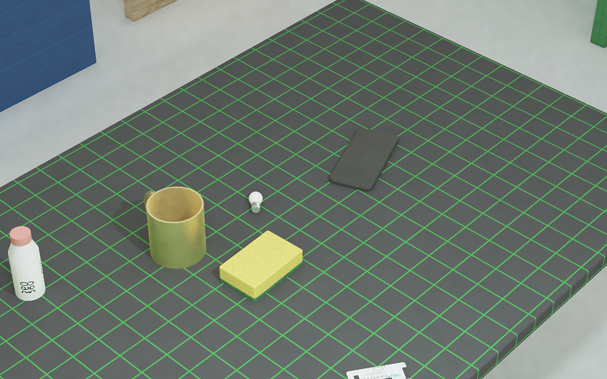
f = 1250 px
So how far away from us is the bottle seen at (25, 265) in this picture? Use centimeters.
About 183 centimetres.
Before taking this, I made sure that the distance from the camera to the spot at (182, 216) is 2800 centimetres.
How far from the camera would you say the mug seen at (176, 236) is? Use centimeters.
It's 189 centimetres away.
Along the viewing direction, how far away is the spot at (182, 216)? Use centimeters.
About 197 centimetres, going by the photo. Is 2800 centimetres a typo?
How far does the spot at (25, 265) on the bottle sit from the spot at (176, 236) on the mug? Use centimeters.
The distance is about 22 centimetres.
